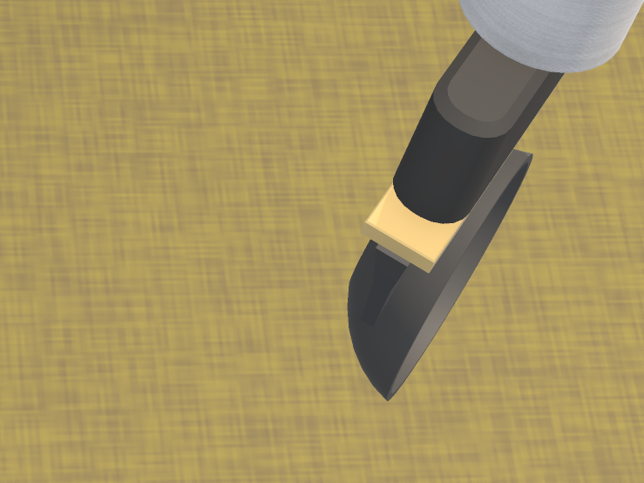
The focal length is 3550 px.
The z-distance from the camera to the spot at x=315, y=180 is 2.68 meters.
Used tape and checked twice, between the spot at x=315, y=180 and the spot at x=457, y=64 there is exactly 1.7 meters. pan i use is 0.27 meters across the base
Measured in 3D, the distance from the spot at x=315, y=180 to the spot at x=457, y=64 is 1.7 meters.
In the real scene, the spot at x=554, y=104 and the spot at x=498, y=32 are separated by 1.79 meters, point to point.
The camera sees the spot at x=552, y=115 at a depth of 2.82 meters.
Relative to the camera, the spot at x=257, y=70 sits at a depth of 2.82 meters.
